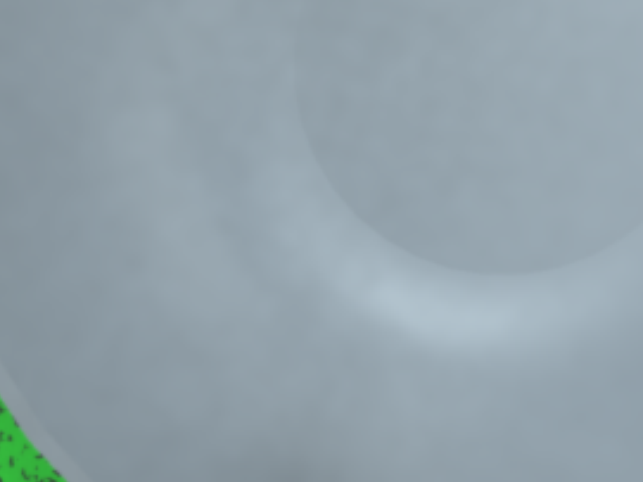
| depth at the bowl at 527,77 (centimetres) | 22 |
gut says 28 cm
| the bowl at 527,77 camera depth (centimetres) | 22 |
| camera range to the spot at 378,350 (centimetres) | 23 |
